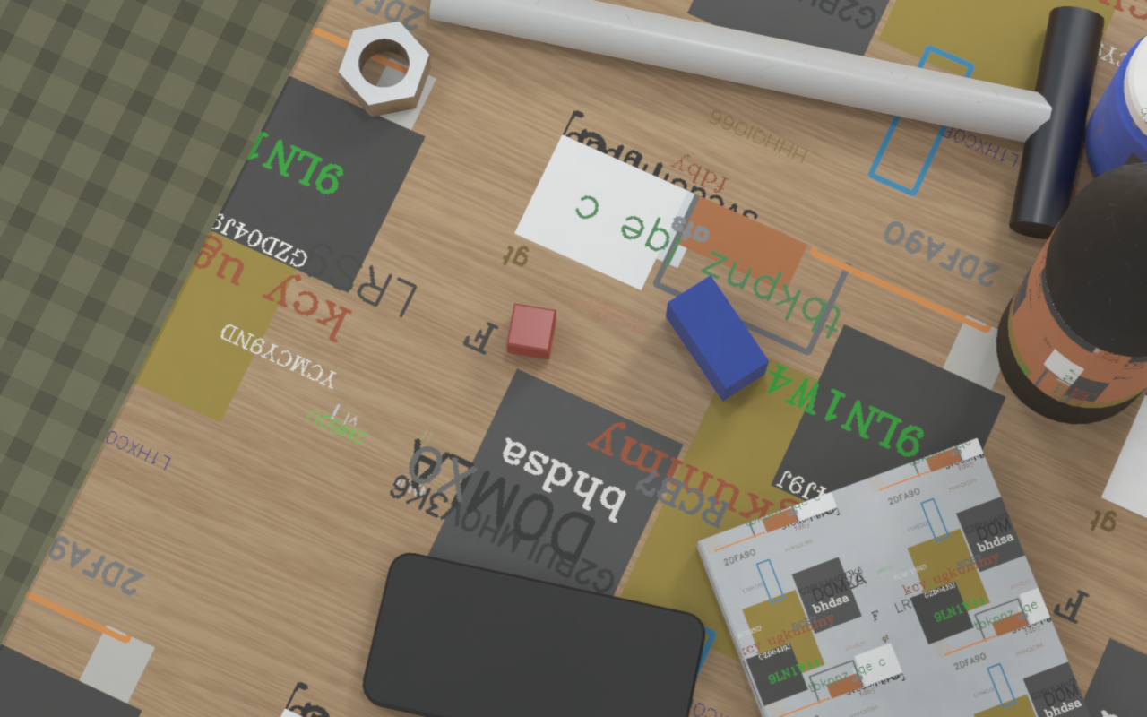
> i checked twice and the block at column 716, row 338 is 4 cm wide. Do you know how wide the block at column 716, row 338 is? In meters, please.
0.04m
